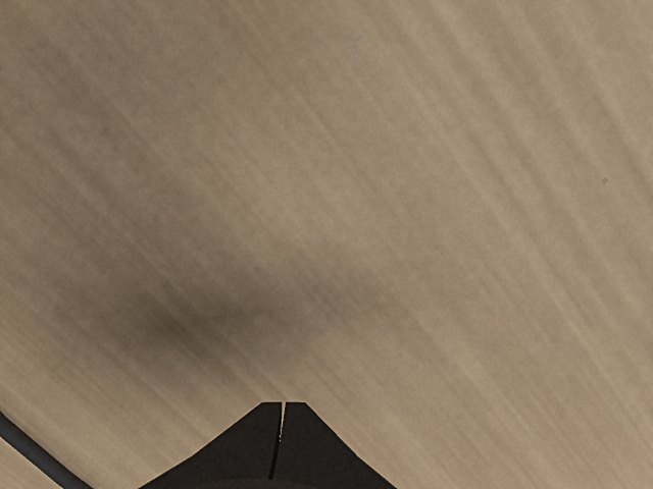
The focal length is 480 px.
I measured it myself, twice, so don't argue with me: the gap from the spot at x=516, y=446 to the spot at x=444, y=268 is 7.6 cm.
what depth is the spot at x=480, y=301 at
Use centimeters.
15.1cm
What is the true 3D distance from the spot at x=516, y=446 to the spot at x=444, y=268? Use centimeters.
7.6cm
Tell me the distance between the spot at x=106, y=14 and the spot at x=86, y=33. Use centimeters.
0.7cm
